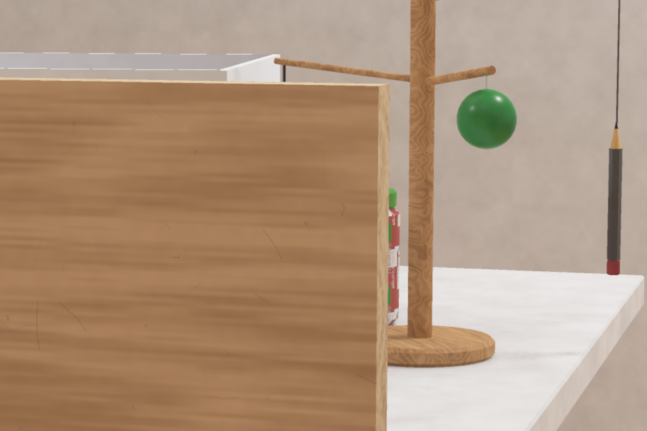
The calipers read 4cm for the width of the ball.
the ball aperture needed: 4cm
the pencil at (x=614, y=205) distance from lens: 147cm
